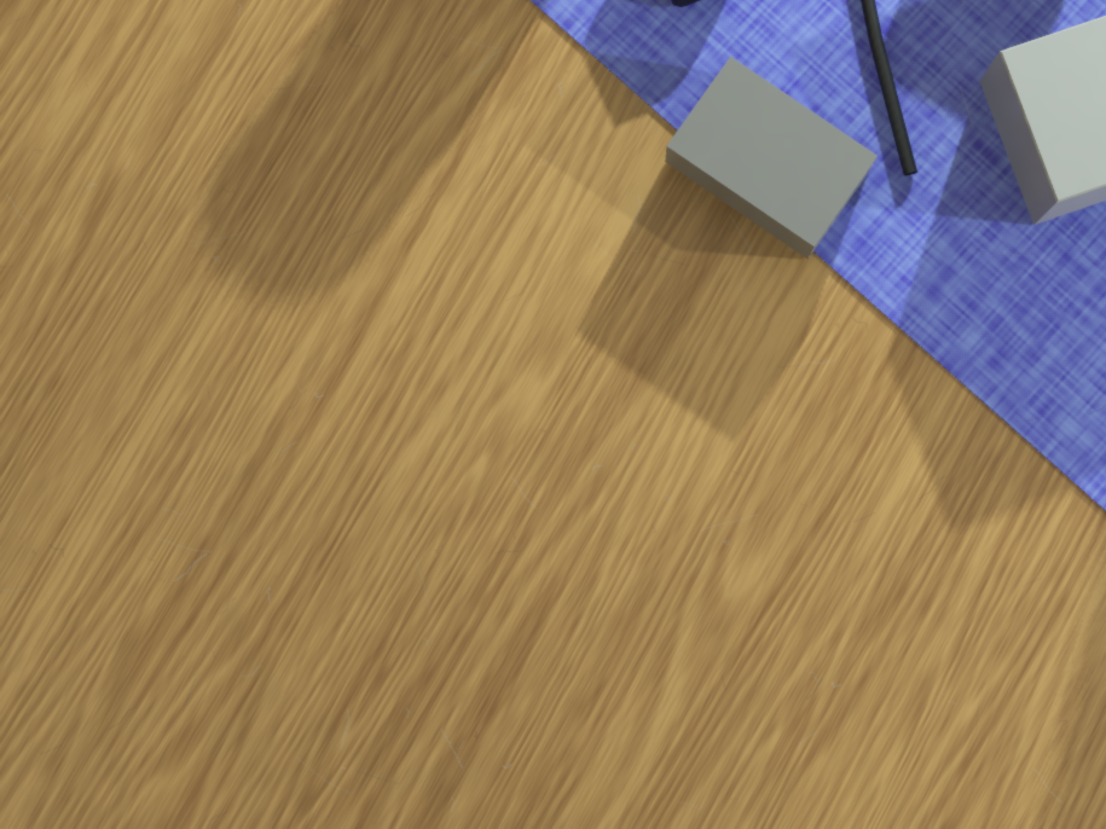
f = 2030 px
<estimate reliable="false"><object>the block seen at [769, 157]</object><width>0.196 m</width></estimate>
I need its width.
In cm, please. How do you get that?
Depth ≈ 90.0 cm
Edge pixels: (733, 208), (803, 106)
Apparent size = √((803 - 733)² + (208 - 106)²) = 124 px
Physical size = depth × apparent size / focal length = 90.0 × 124 / 2030 = 5.5 cm
